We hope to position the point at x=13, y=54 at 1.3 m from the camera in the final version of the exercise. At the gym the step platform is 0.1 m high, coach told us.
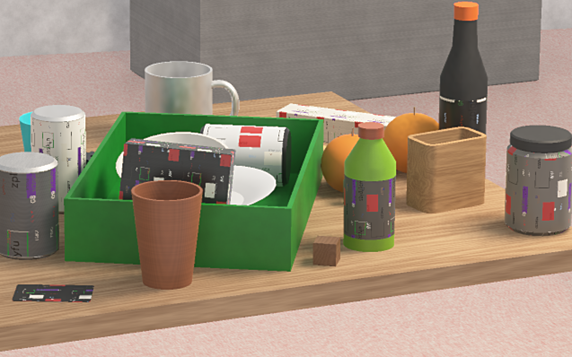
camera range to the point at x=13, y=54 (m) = 6.2
